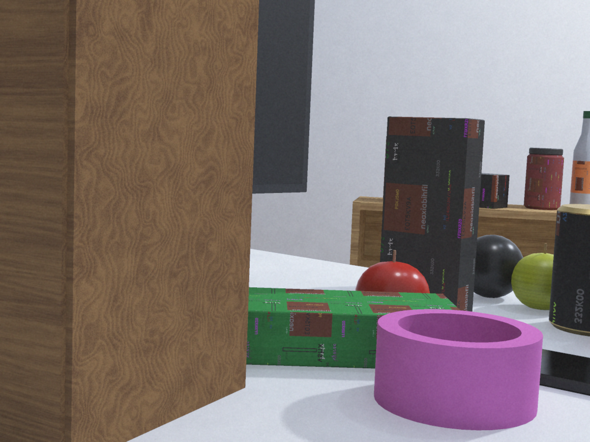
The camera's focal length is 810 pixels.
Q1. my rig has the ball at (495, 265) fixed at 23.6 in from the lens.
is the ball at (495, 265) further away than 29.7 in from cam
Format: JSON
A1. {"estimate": false}

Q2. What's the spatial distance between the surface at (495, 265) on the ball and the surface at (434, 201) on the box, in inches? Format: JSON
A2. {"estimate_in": 3.7}

